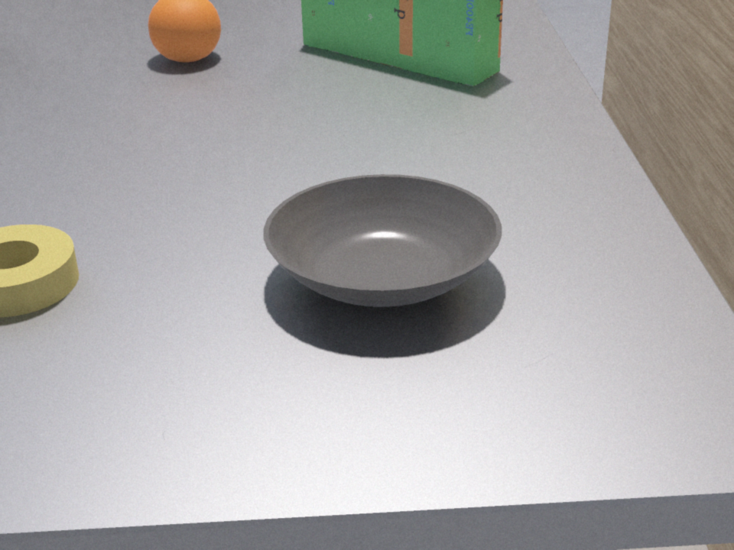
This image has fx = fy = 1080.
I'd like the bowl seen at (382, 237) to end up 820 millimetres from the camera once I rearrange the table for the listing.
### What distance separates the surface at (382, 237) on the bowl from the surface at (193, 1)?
352 millimetres

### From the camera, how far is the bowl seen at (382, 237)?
642 millimetres

